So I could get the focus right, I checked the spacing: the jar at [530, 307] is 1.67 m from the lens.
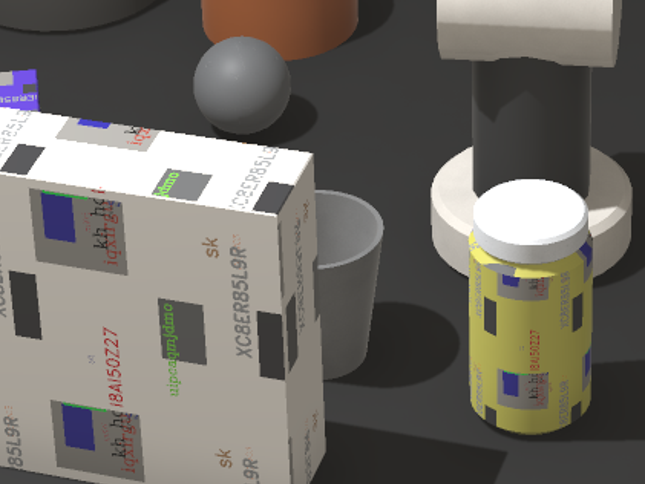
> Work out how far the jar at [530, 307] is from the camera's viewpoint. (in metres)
1.67 m.
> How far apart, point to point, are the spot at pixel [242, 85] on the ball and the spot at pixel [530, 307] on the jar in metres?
0.32 m.
